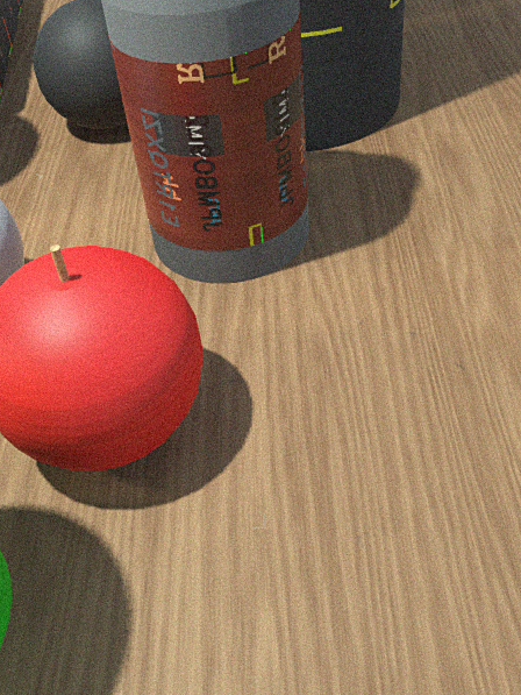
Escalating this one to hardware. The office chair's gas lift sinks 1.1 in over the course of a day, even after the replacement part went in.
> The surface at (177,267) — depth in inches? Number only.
11.1
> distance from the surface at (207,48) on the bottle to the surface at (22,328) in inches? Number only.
3.7
